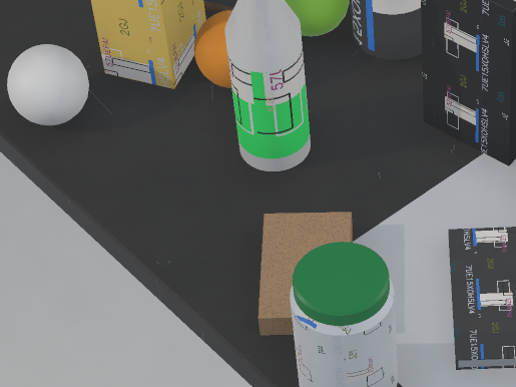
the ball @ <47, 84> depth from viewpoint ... 1.59 meters.
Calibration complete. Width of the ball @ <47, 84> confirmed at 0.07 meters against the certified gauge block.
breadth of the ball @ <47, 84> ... 0.07 meters.
